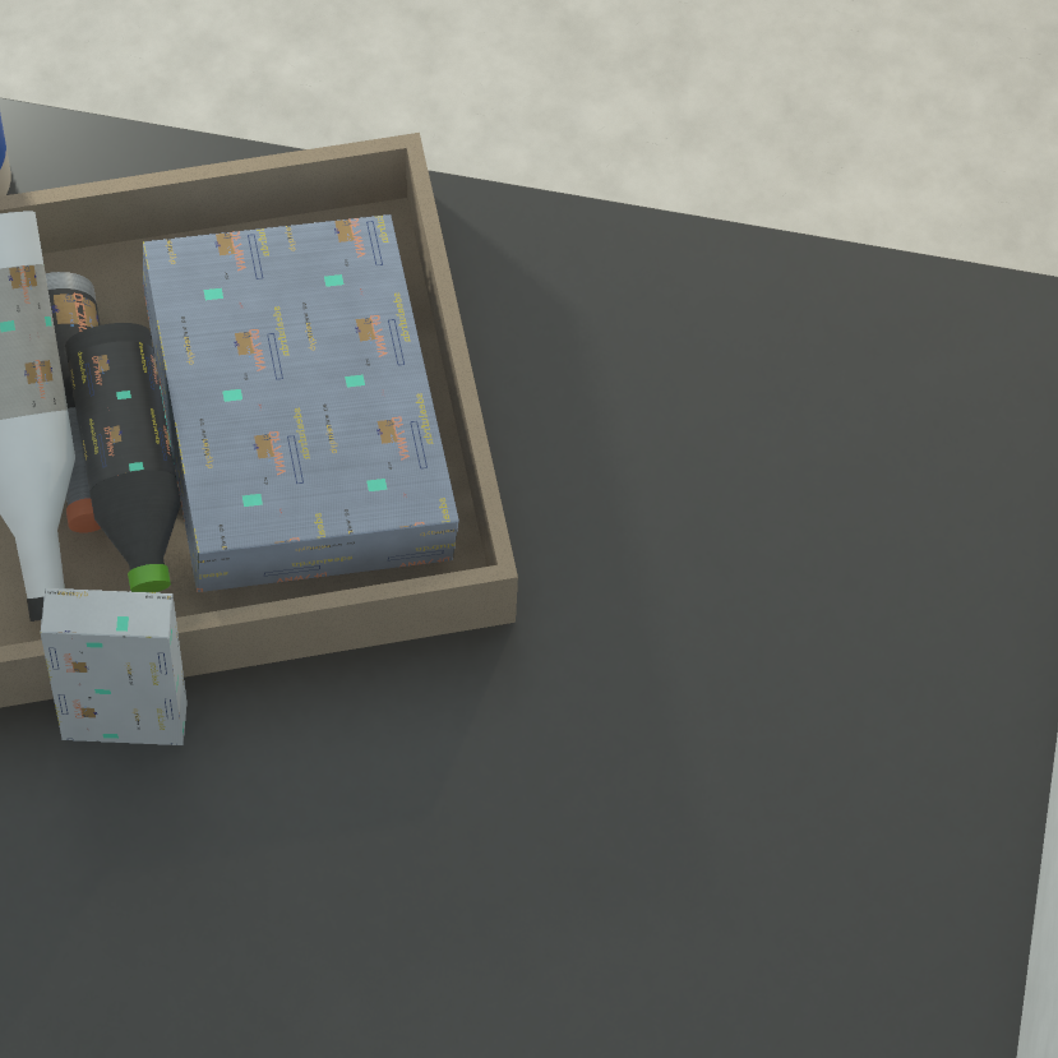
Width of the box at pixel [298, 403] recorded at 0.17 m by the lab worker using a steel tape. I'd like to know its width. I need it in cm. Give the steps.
True size: about 17.0 cm (given)
Answer: 17.0 cm
